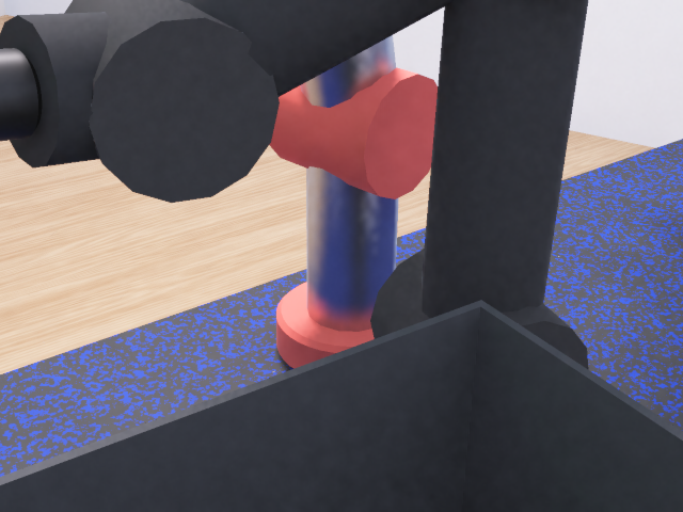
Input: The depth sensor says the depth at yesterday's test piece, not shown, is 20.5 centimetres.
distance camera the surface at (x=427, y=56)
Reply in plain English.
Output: It's 323.2 centimetres away.
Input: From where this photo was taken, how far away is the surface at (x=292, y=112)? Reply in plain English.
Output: It's about 72.1 centimetres away.
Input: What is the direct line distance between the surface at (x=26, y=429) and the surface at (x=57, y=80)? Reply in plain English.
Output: approx 36.7 centimetres
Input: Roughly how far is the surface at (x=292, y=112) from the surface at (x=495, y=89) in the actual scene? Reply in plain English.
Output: That's roughly 25.9 centimetres.
